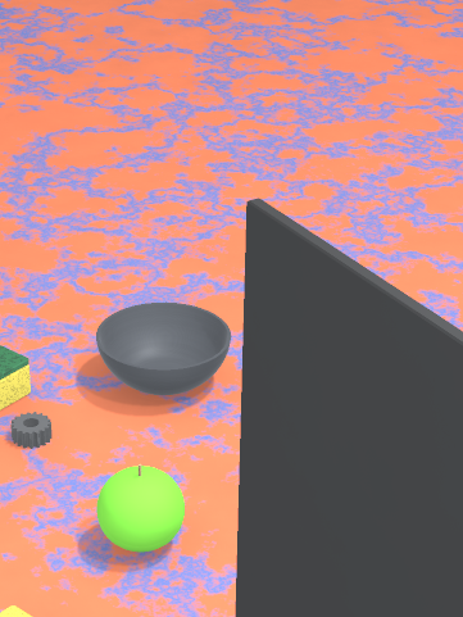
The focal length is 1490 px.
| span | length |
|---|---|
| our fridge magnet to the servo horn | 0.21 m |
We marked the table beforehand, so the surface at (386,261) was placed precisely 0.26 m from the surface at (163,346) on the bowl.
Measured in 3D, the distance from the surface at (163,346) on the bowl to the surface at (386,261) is 0.26 m.
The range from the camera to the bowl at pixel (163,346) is 1.18 m.
